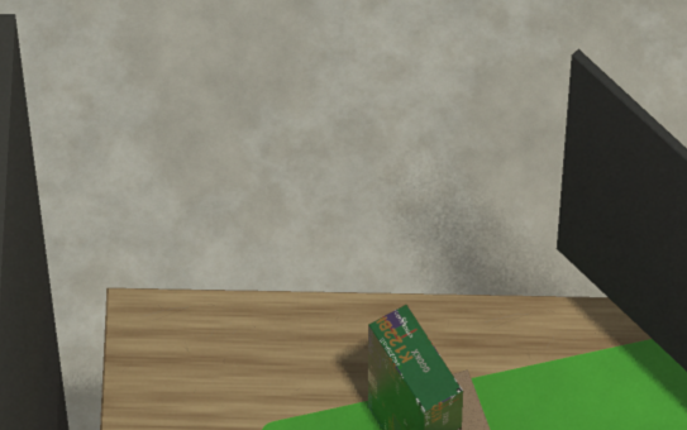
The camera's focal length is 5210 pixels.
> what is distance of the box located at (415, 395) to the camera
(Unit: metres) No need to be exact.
4.3
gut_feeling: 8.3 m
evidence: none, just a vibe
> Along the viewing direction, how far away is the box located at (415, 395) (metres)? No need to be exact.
4.3
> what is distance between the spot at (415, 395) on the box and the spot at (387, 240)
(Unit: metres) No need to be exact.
0.9
